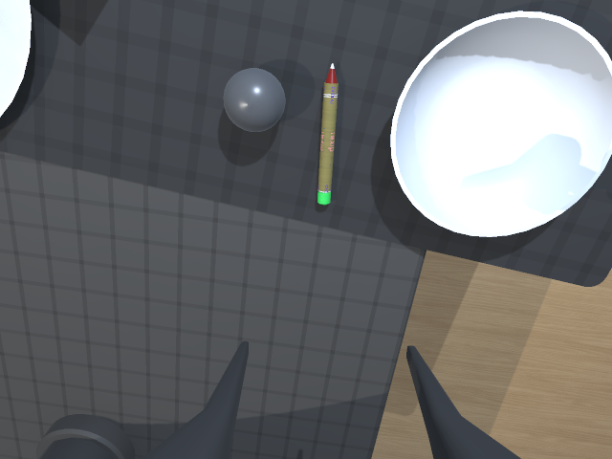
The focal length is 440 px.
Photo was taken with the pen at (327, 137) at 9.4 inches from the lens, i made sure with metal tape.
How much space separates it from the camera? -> 9.4 inches
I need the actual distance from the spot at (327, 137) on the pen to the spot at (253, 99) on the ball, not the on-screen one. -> 1.9 inches
